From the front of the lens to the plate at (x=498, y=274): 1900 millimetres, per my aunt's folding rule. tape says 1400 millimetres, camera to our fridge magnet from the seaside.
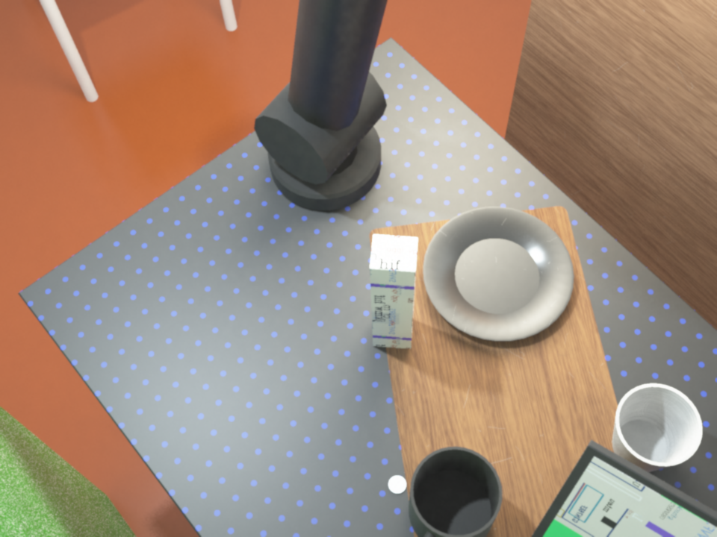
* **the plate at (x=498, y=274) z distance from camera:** 1900 millimetres
